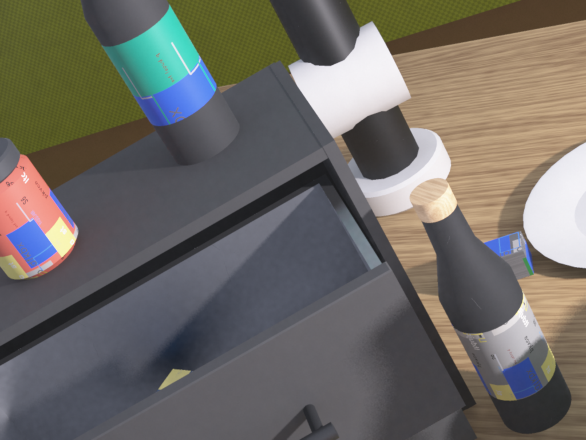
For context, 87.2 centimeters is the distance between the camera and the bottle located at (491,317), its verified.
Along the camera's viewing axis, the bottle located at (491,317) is 87.2 centimeters out.
